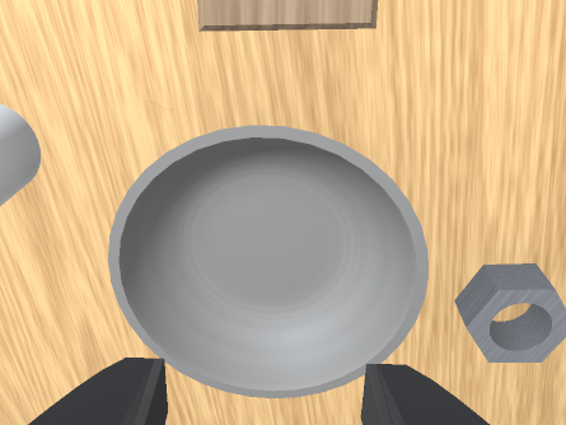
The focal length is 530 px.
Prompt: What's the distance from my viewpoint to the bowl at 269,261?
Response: The camera is 159 millimetres from the bowl at 269,261.

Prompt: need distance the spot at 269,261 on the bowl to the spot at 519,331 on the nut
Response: ~79 millimetres

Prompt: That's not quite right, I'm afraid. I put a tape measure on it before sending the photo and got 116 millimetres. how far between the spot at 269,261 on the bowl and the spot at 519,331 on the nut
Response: I get 116 millimetres.

